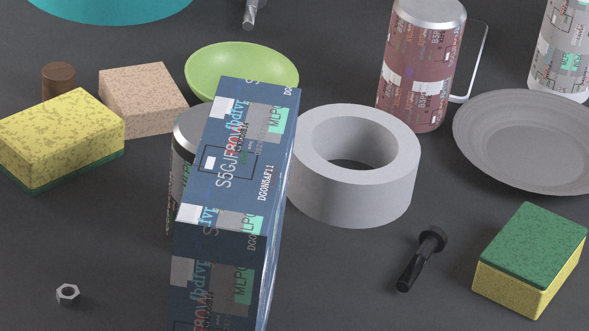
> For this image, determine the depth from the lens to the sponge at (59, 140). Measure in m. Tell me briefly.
Close to 1.151 m.
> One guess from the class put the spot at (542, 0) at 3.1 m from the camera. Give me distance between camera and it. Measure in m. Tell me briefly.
Approximately 1.497 m.
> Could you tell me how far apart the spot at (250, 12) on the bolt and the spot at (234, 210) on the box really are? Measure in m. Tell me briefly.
Close to 0.555 m.
